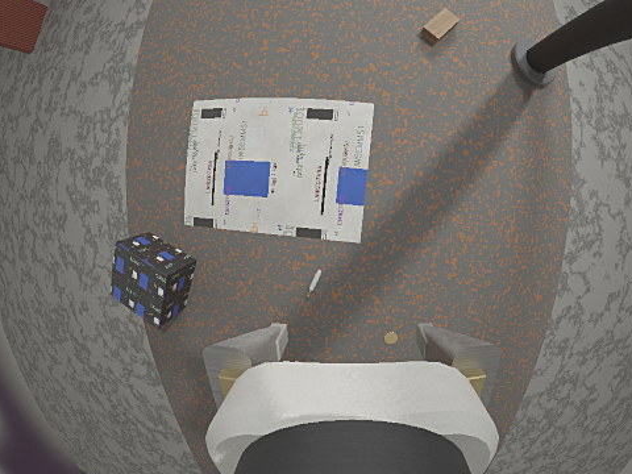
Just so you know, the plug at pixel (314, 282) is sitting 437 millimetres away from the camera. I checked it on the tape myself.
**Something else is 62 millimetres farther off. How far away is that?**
499 millimetres.

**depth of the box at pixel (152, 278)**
Around 384 millimetres.

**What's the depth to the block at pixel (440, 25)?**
Around 322 millimetres.

